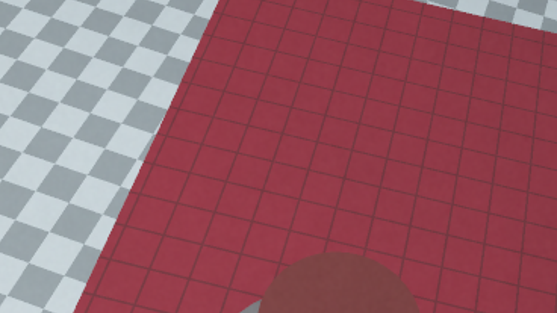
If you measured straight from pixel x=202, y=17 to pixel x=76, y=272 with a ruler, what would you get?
14.3 cm

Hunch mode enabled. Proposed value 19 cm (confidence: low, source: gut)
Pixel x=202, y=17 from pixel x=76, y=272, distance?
14.3 cm

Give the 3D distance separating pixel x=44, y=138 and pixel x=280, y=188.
10 cm

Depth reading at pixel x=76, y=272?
29.4 cm

